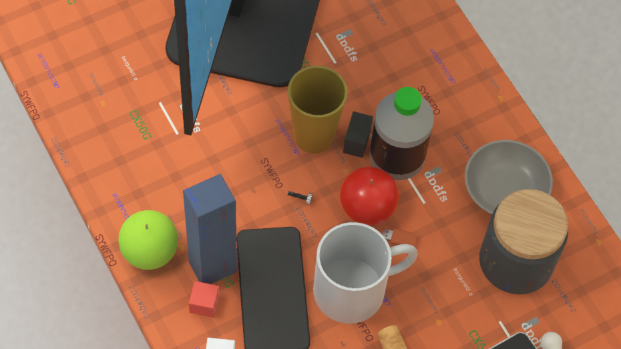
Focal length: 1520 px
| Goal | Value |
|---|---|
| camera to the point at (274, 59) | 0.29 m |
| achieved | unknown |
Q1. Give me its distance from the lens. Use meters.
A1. about 1.87 m

